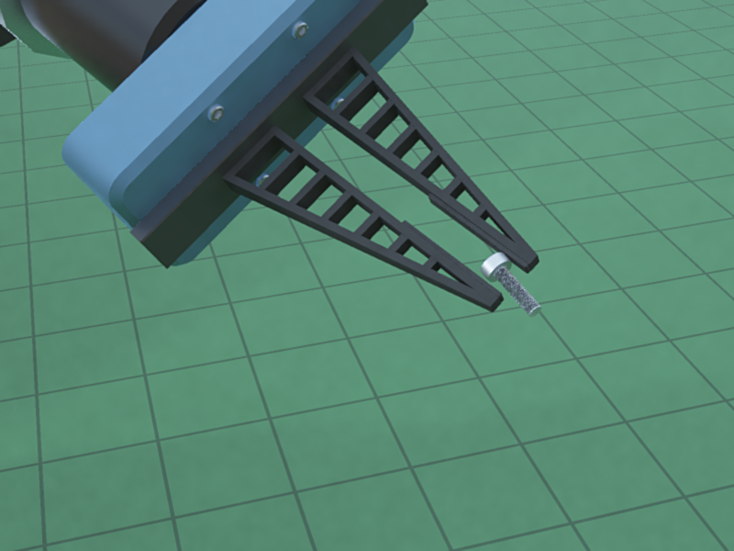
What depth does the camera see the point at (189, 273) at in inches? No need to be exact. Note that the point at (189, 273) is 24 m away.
About 24 in, going by the photo. Is 24 m a typo?
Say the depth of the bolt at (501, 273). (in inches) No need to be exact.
11 in
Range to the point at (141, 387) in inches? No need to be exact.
21 in
